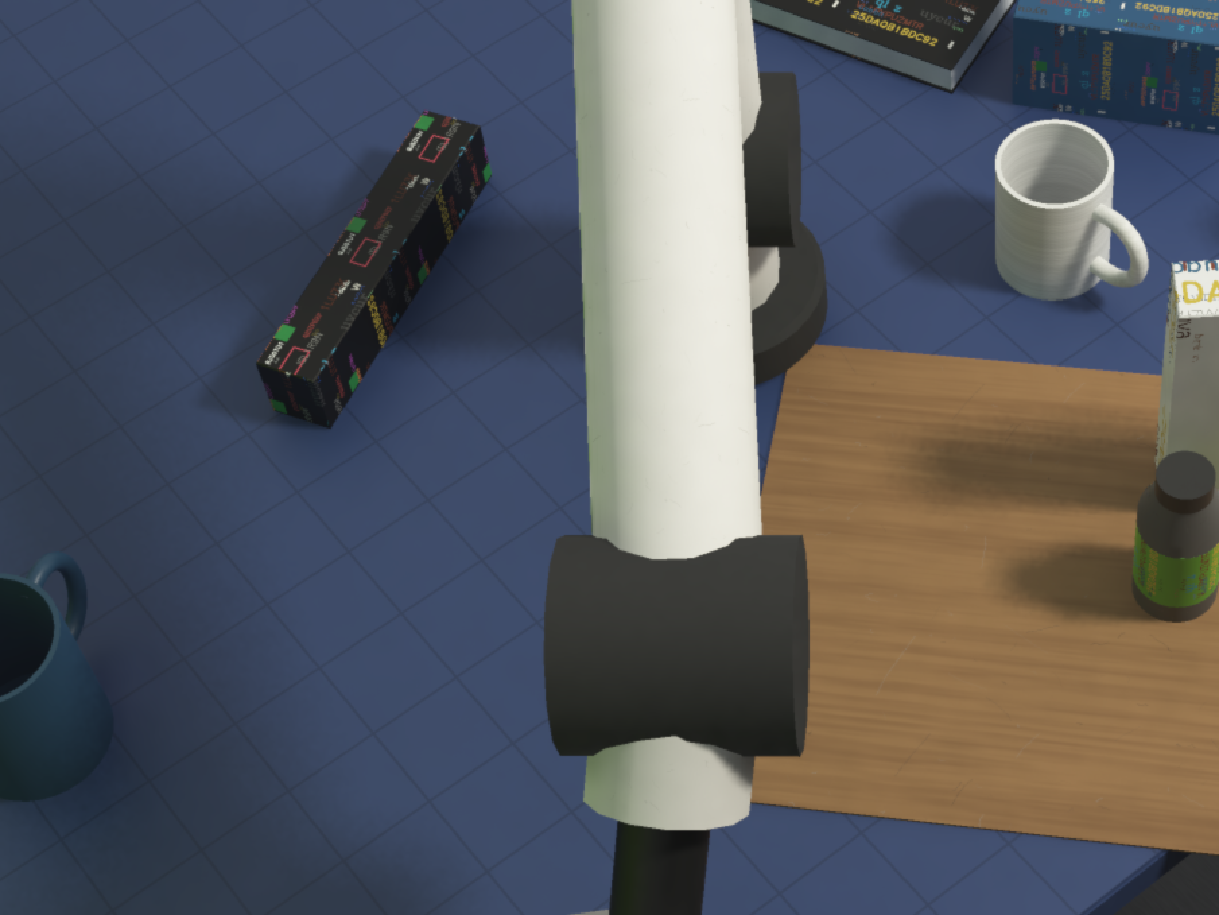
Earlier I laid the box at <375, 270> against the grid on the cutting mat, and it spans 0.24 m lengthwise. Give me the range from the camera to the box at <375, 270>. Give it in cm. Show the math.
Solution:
True size = 24.0 cm (given)
Endpoints: (282, 412), (467, 122)
Apparent size = √((467 − 282)² + (412 − 122)²) = 344 px
Focal length ≈ 2630 px
Distance = focal length × true size ÷ apparent size = 2630 × 24.0 ÷ 344 = 183.5 cm
